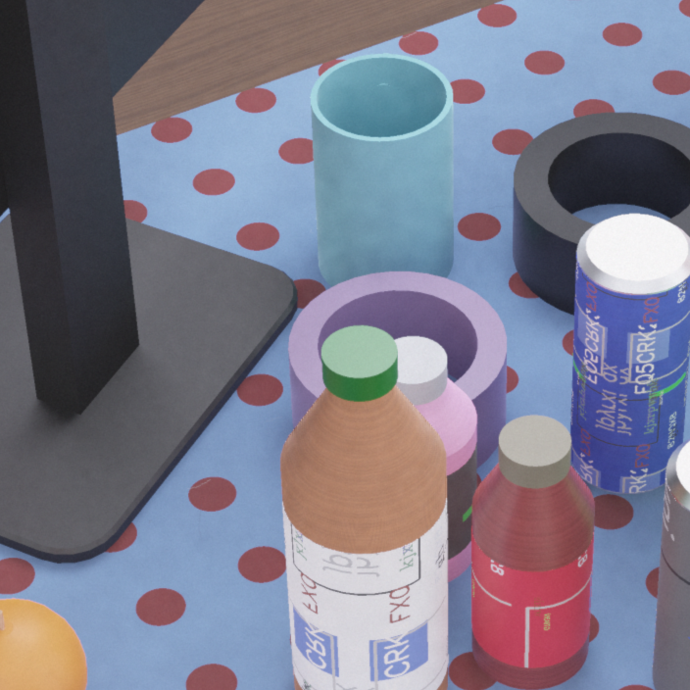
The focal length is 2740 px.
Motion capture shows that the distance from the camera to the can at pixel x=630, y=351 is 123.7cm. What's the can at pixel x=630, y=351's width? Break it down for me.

Distance from the camera = 123.7 cm (from the question)
Edge pixels: (573, 352), (689, 356)
Span in the image = √((689 − 573)² + (356 − 352)²) = 116 px
Actual span = distance from the camera × span in the image ÷ focal length = 123.7 × 116 ÷ 2740 = 5.2 cm
